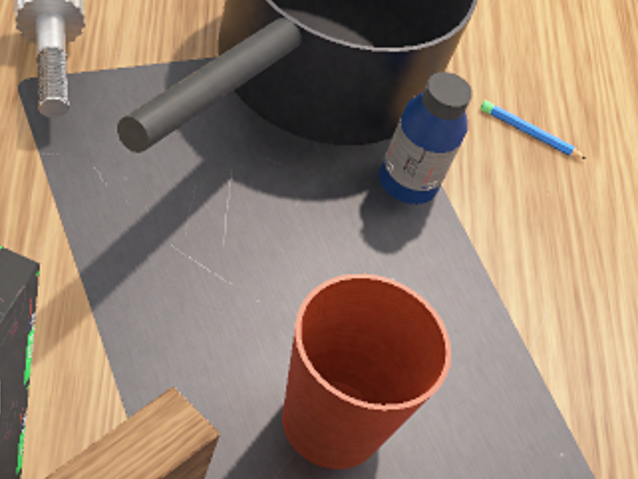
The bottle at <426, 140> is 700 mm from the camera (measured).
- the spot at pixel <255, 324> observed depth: 663 mm.
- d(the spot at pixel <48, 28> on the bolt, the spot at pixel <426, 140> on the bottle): 223 mm.
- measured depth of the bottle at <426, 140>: 700 mm.
